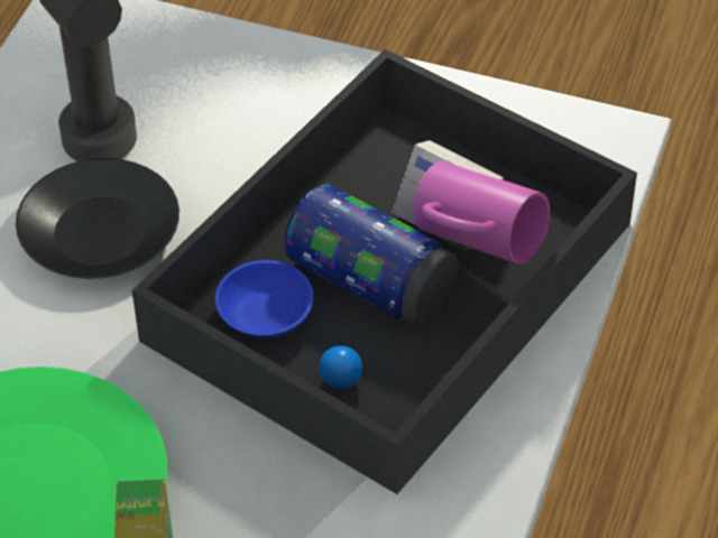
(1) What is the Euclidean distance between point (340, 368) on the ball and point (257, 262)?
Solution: 0.16 metres
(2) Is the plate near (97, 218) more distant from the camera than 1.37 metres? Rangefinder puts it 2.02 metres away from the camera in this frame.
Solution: Yes
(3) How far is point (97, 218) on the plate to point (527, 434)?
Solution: Straight line: 0.49 metres.
